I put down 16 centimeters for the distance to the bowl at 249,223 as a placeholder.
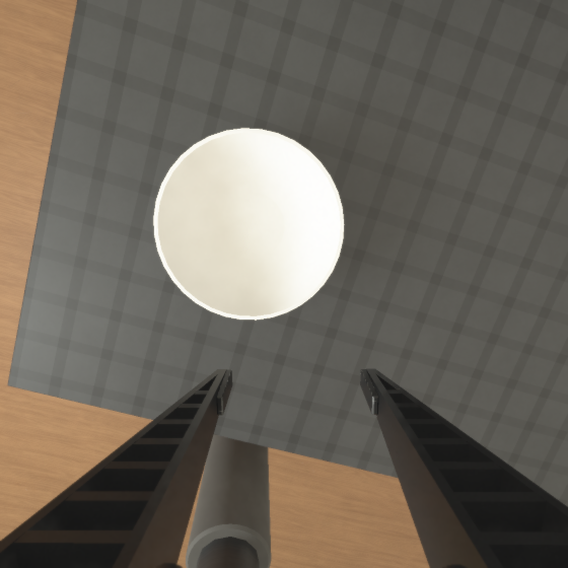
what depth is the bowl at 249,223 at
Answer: Around 33.2 centimeters.
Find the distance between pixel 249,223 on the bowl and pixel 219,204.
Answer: Roughly 3.1 centimeters in a straight line.
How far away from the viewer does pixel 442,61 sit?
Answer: The camera is 31.7 centimeters from pixel 442,61.
